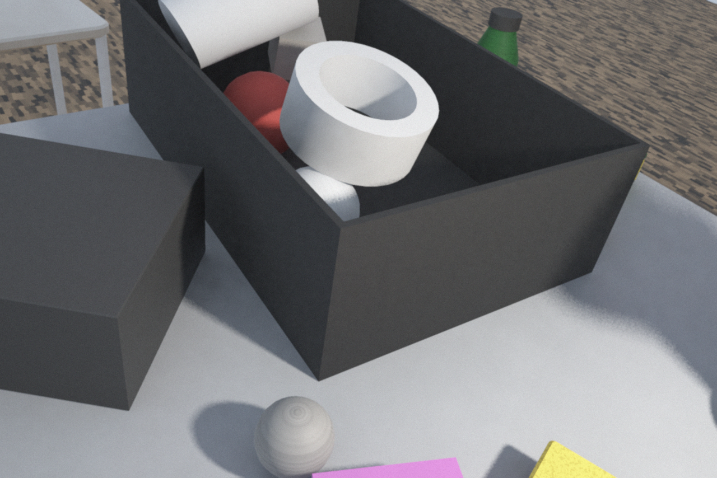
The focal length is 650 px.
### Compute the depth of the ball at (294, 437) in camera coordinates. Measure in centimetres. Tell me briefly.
Maybe 32.5 cm.

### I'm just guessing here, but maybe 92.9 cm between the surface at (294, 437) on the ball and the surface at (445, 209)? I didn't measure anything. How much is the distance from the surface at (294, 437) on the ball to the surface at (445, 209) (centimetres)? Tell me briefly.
Somewhere around 15 cm.

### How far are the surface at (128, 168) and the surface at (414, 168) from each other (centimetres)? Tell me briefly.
Approximately 28.3 cm.

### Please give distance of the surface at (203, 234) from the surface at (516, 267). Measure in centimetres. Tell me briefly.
roughly 22.7 cm

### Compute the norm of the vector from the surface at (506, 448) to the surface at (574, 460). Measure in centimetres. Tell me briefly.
The distance is about 4.4 cm.

